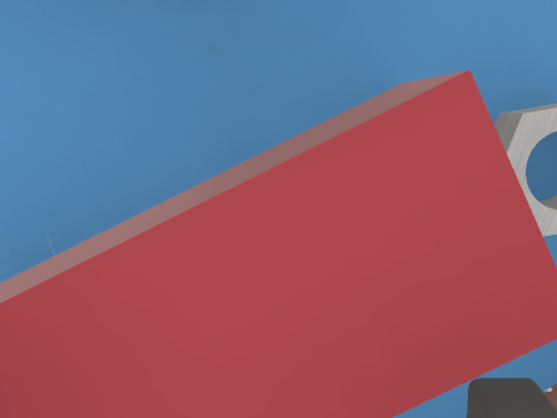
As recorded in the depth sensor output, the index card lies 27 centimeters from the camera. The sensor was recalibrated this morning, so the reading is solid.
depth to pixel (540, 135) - 13.2 centimeters
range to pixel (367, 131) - 9.7 centimeters
